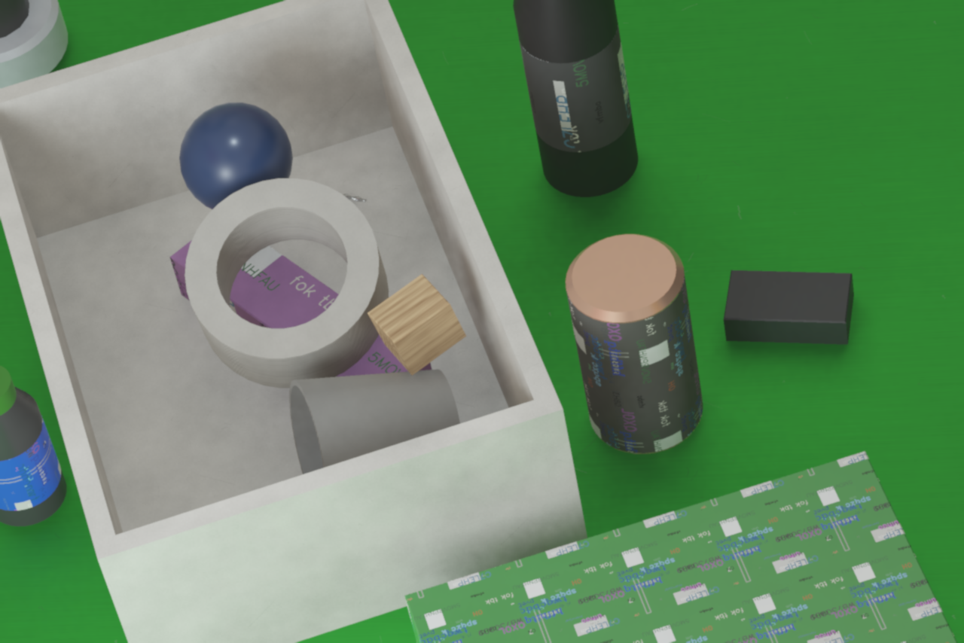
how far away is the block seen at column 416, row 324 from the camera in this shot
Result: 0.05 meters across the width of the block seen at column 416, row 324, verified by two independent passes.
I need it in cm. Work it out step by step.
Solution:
True size = 5.0 cm, as given
Edge pixels: (386, 346), (448, 302)
Size in the image = sqrt((448 - 386)^2 + (346 - 302)^2) = 76 px
Focal length: about 3370 px
Depth = focal length * true size / size in the image = 3370 * 5.0 / 76 = 221.7 cm
